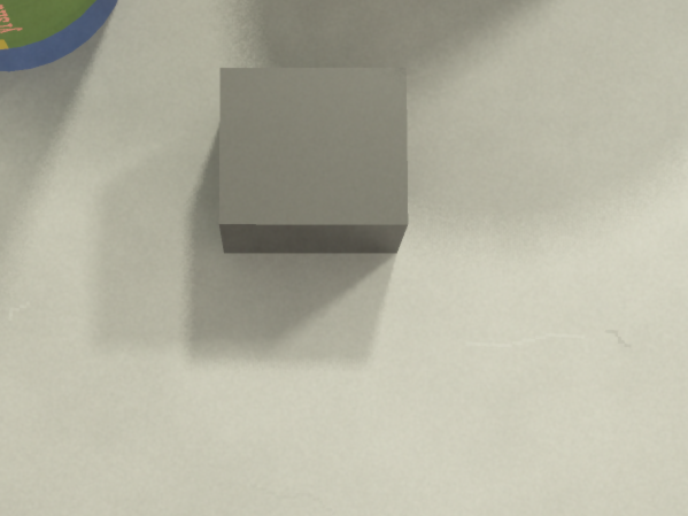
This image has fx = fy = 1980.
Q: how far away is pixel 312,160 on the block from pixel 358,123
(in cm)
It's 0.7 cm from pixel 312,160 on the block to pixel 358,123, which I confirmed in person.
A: Straight line: 0.7 cm.
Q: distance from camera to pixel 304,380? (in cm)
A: The camera is 25 cm from pixel 304,380.
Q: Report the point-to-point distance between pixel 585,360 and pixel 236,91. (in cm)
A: Straight line: 5.7 cm.
